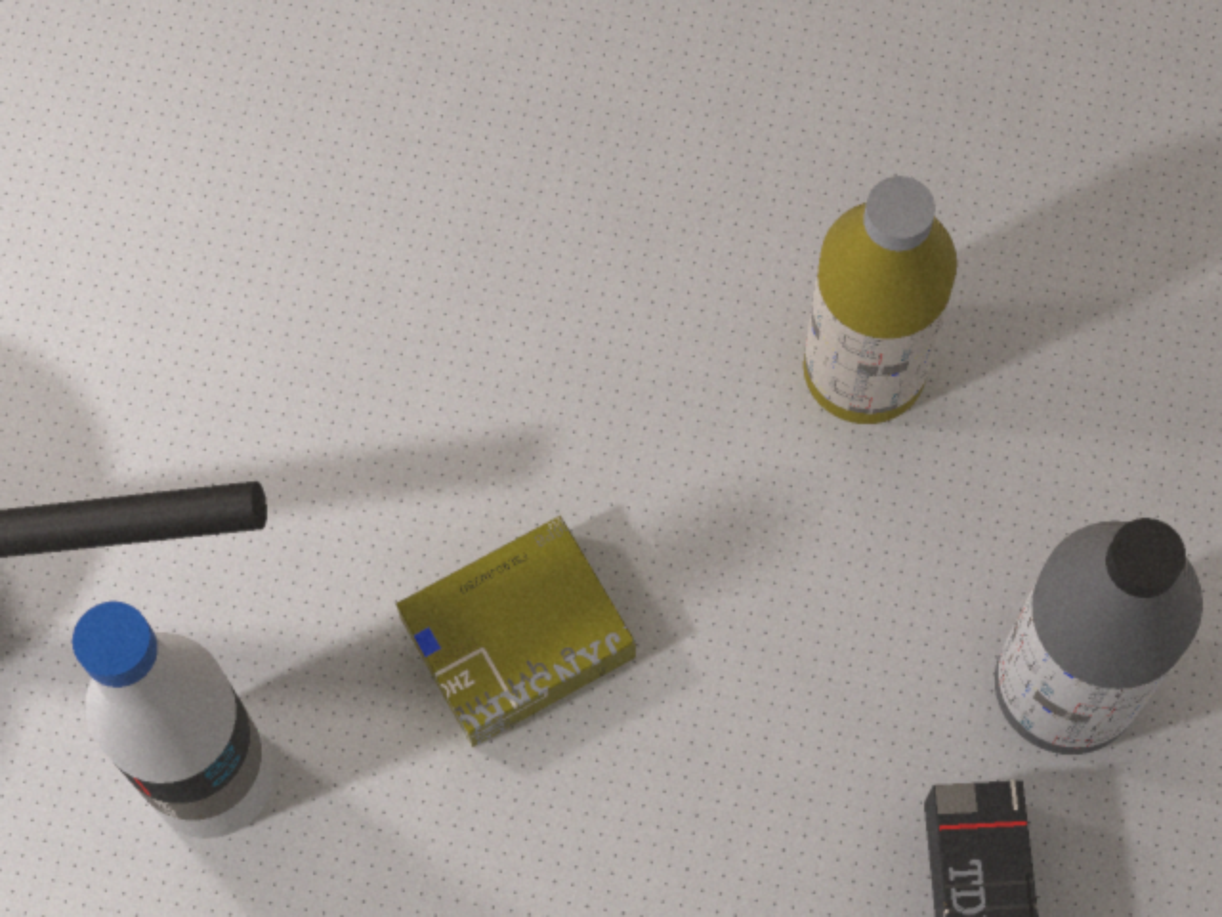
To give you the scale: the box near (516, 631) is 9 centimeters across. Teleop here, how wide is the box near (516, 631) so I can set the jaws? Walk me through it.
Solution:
Actual size = 9.0 cm (given)
So the width is 9.0 cm.
